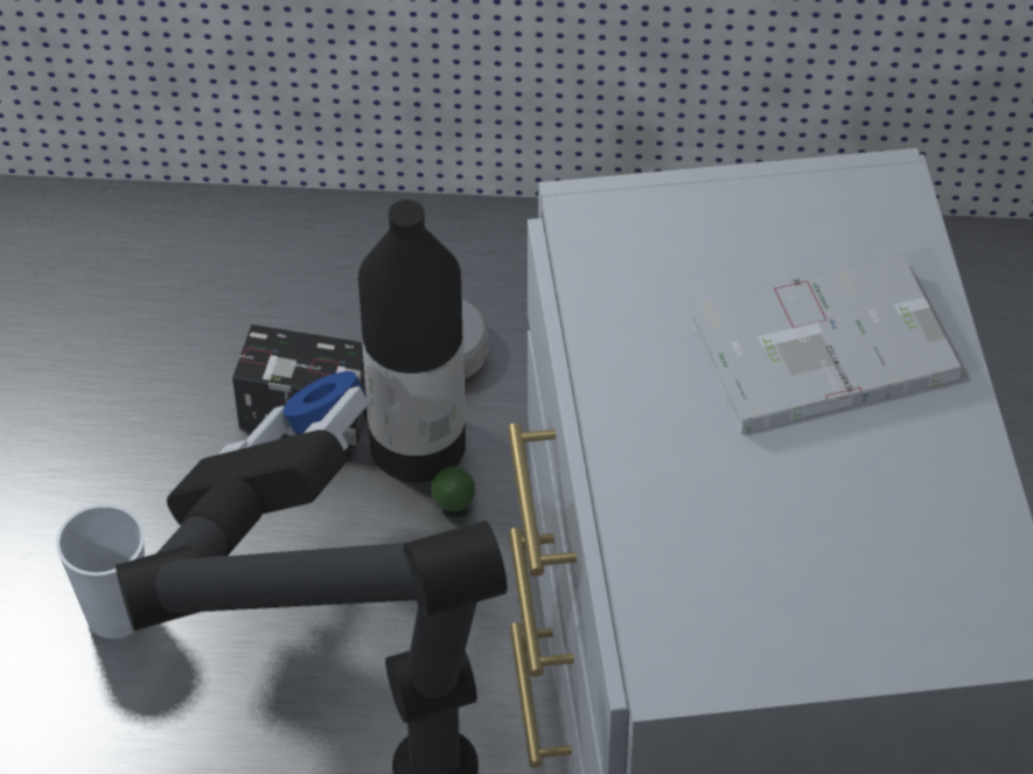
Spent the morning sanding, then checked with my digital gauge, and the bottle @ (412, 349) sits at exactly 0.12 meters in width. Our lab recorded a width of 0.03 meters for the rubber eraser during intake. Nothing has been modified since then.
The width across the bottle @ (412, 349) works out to 0.12 meters.
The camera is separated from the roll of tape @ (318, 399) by 3.27 meters.
